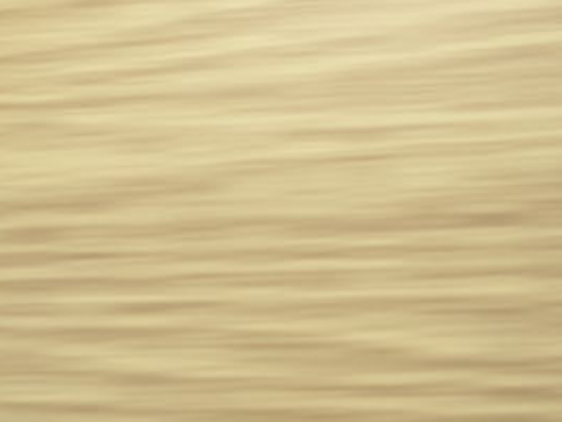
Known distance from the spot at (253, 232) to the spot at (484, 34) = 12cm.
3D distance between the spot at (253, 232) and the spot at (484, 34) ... 12cm.
